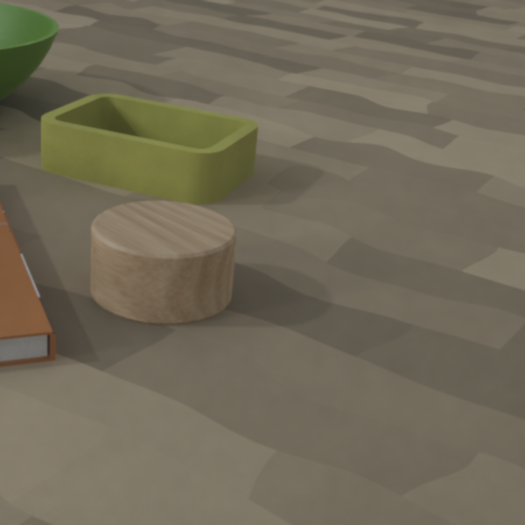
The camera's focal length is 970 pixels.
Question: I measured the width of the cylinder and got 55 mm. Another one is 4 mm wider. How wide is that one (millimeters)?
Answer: 59 mm

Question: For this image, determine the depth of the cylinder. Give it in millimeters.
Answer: About 359 mm

